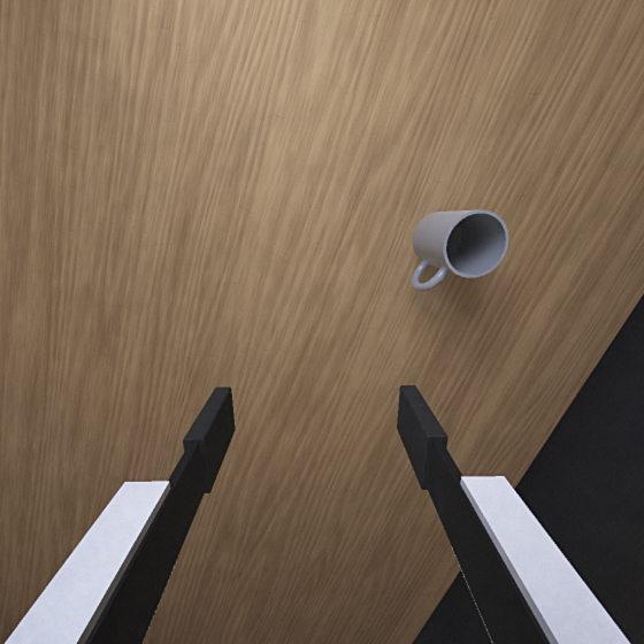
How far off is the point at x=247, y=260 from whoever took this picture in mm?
410 mm
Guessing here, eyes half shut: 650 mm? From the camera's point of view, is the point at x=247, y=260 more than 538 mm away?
No
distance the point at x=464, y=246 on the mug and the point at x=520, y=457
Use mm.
381 mm
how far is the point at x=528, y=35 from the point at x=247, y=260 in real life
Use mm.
406 mm
